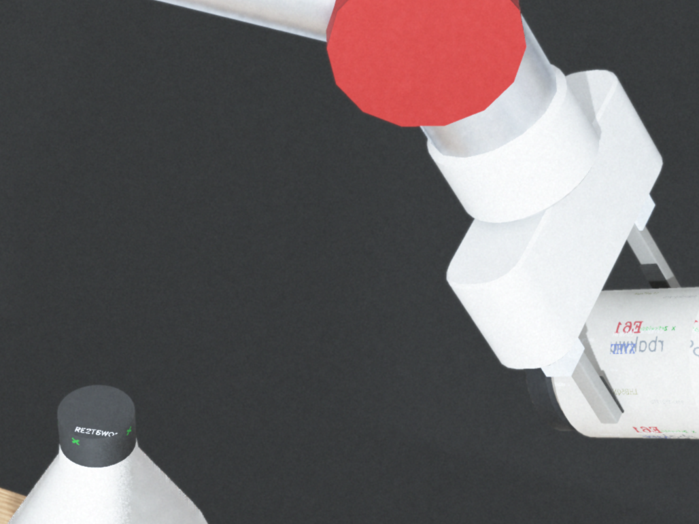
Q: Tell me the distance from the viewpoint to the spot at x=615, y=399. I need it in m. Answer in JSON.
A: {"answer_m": 1.029}
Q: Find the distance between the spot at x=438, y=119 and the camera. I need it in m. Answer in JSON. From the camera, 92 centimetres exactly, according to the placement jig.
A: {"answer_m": 0.92}
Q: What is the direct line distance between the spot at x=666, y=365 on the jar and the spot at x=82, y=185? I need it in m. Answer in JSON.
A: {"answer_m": 1.493}
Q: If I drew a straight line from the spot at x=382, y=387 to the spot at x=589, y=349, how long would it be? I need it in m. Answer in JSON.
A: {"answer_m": 1.158}
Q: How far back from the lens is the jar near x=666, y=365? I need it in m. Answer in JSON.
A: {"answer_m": 1.009}
